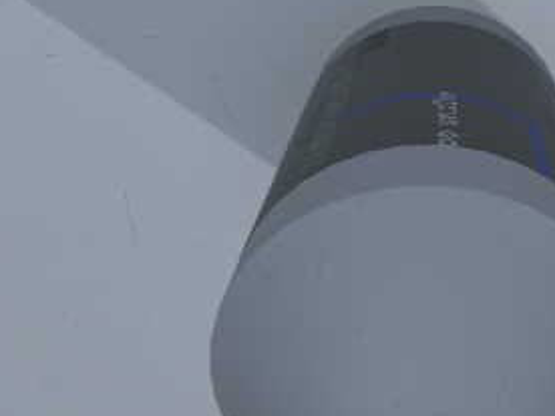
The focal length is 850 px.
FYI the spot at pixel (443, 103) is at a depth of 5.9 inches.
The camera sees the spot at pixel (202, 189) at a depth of 9.8 inches.
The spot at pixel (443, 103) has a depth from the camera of 5.9 inches.
